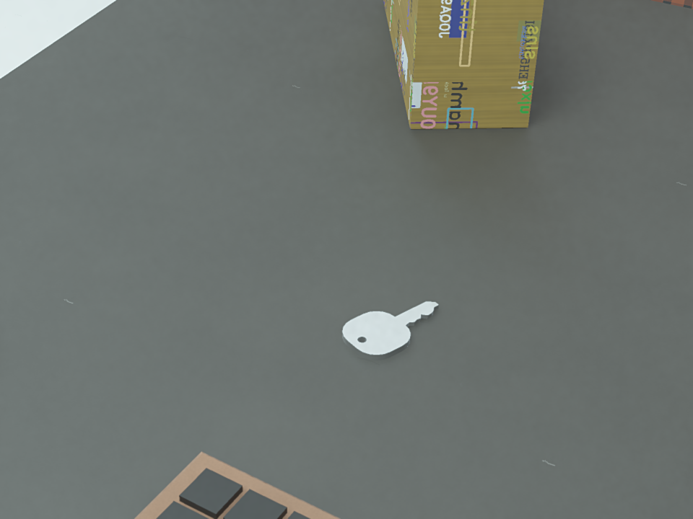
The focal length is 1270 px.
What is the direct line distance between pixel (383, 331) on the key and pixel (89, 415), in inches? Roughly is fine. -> It's about 5 inches.
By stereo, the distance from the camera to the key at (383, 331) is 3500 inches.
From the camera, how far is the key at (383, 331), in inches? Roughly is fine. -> That 3500 inches doesn't fit this picture. I'd estimate 21 inches.
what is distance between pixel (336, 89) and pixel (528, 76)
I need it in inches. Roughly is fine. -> My estimate is 4 inches.
